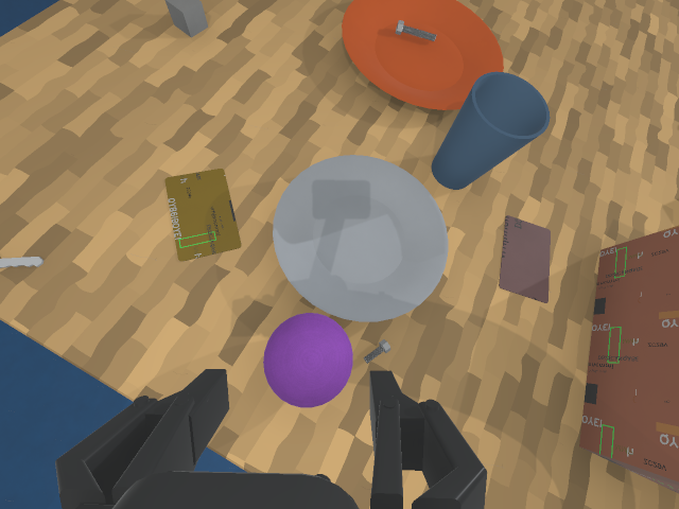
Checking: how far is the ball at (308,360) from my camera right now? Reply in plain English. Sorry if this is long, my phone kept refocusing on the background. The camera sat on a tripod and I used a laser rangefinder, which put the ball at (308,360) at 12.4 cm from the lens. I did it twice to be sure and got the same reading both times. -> The depth at the ball at (308,360) is 12.4 cm.
